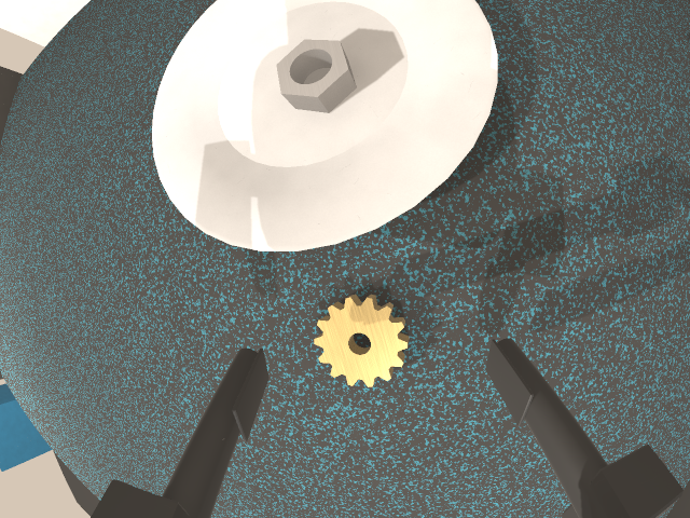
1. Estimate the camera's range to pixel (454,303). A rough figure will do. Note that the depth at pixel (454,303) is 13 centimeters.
13 centimeters.
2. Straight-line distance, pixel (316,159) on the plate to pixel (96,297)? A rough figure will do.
About 22 centimeters.
